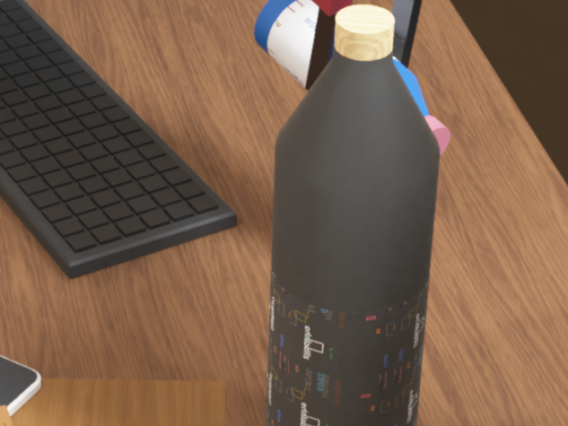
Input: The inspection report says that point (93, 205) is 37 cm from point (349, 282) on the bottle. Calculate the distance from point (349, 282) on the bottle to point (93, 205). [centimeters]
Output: 37 cm
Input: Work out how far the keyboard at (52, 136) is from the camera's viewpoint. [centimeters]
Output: approximately 148.6 cm
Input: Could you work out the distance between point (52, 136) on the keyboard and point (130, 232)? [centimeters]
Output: approximately 13.5 cm
